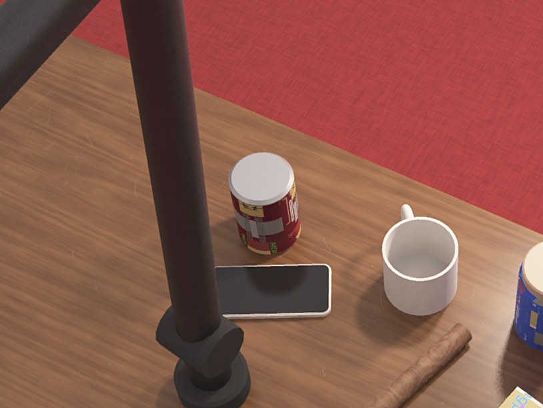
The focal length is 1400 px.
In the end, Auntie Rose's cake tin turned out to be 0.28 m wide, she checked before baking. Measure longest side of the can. I make the can about 0.12 m.
